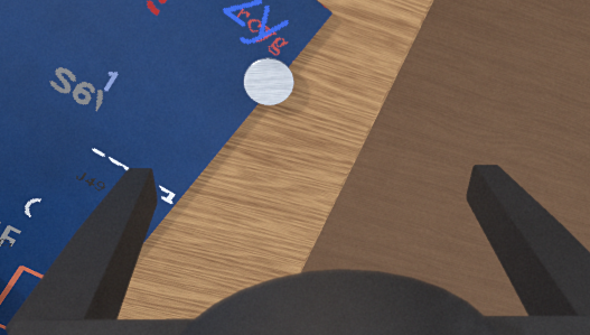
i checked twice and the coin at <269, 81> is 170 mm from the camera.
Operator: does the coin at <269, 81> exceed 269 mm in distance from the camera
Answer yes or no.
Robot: no
